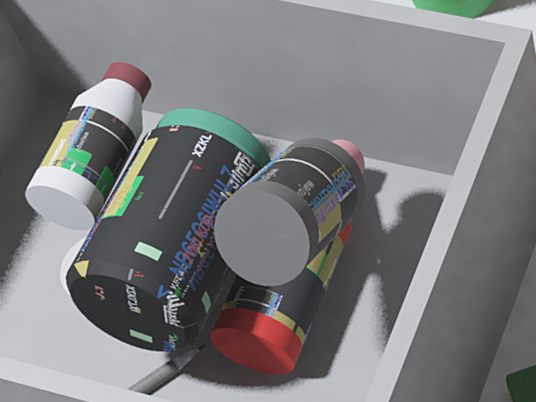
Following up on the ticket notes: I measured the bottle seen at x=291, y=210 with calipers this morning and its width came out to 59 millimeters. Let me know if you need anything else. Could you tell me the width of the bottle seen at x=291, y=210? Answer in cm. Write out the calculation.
True size ≈ 5.9 cm (given)
So the width is 5.9 cm.
